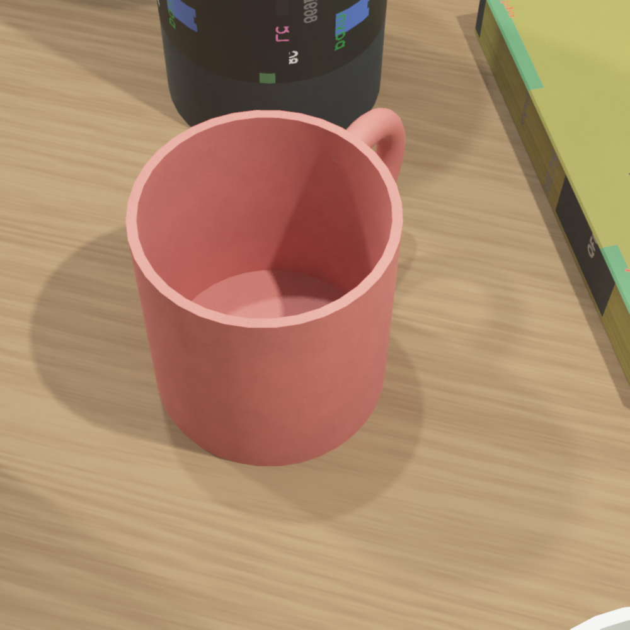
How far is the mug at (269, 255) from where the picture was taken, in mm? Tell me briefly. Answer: Roughly 423 millimetres from the viewpoint.
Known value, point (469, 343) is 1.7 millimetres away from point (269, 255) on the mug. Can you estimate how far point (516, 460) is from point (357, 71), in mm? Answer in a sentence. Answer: I get 159 millimetres.
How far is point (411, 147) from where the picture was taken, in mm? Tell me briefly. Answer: 469 millimetres or so.
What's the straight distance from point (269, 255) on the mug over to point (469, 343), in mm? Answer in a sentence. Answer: 1.7 millimetres can't be right. It looks like about 77 millimetres.
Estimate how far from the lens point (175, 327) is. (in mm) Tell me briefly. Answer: 337 millimetres from the camera.
